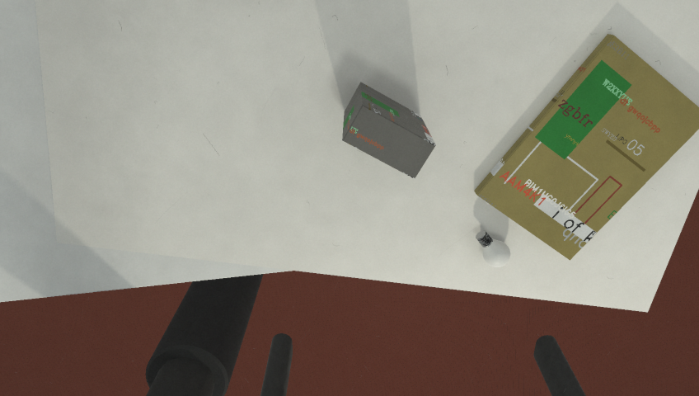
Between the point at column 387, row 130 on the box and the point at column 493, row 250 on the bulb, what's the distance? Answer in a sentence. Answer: In the real scene, the point at column 387, row 130 on the box and the point at column 493, row 250 on the bulb are separated by 7.5 inches, point to point.
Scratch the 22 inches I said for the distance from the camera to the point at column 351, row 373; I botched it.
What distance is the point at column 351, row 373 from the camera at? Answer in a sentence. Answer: The point at column 351, row 373 sits 61.8 inches from the camera.
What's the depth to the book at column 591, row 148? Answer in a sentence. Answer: The book at column 591, row 148 has a depth from the camera of 18.5 inches.
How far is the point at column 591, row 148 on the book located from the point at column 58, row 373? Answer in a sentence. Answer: A straight line from the point at column 591, row 148 on the book to the point at column 58, row 373 would be 65.5 inches long.
